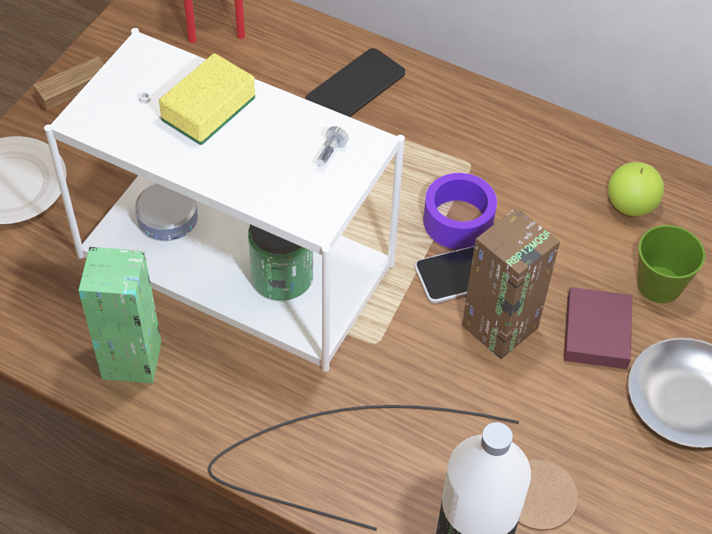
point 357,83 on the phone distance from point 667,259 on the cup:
0.5 m
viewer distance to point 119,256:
1.6 m
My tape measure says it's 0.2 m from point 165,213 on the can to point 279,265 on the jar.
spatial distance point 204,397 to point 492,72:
0.8 m
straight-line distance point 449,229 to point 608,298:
0.2 m
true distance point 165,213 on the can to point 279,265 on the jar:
0.2 m
